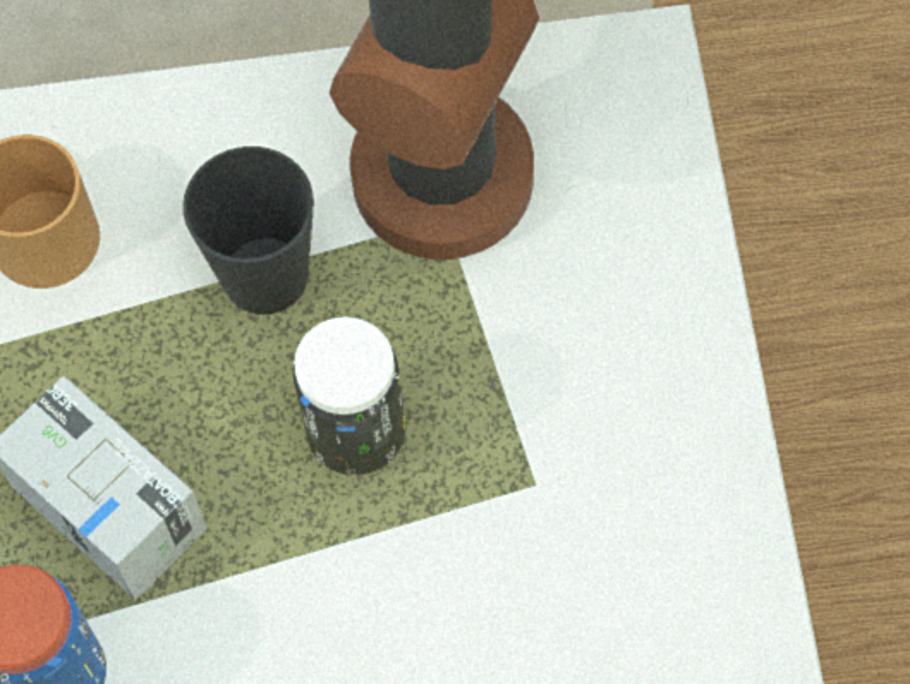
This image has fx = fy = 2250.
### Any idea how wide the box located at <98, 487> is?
0.08m.

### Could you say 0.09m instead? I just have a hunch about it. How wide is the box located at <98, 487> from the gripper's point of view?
0.08m.

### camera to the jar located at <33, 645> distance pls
1.39m.

